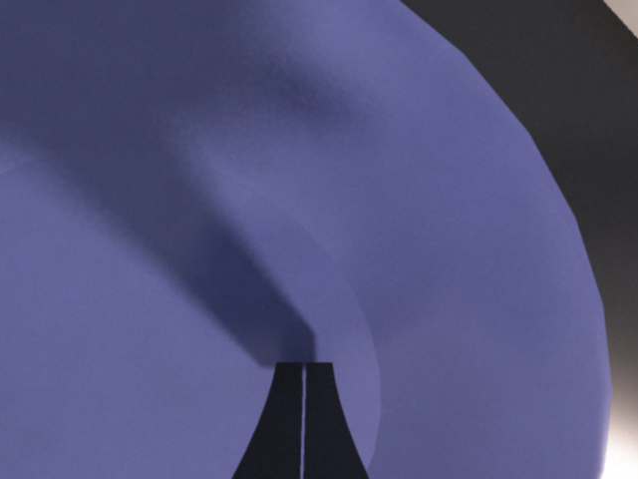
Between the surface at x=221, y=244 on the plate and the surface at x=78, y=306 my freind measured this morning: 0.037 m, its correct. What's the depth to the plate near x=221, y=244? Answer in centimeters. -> roughly 11.9 centimeters
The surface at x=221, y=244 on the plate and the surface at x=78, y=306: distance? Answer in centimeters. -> 3.7 centimeters
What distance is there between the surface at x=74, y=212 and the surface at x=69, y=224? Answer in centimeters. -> roughly 0.3 centimeters
